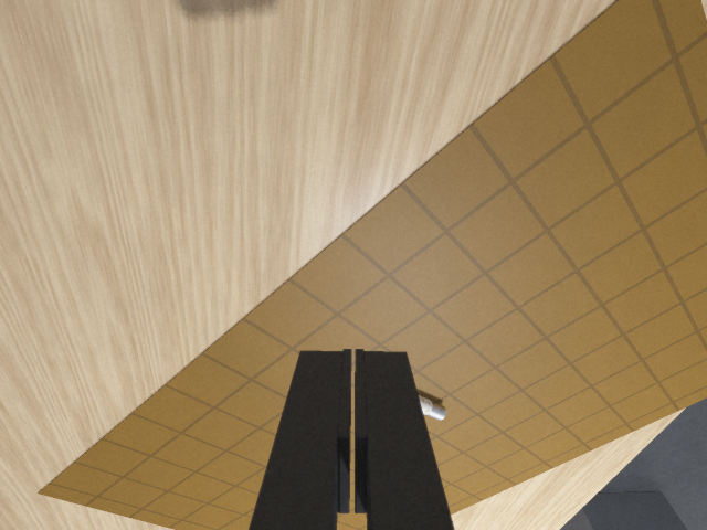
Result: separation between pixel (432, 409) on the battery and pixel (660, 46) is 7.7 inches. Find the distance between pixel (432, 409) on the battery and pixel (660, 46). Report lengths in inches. 7.7 inches
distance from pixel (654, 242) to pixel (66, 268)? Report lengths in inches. about 10.2 inches
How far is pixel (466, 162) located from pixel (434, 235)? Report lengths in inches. about 1.3 inches
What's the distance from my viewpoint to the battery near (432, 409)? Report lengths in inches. about 9.2 inches
